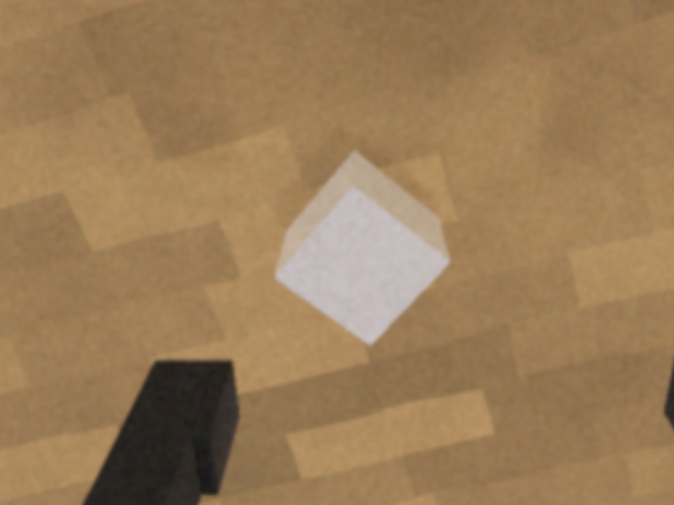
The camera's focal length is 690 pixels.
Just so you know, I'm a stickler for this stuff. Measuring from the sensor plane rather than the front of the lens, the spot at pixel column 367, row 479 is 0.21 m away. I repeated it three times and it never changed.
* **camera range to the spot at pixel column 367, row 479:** 0.21 m
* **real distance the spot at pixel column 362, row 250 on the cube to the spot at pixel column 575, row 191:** 0.06 m
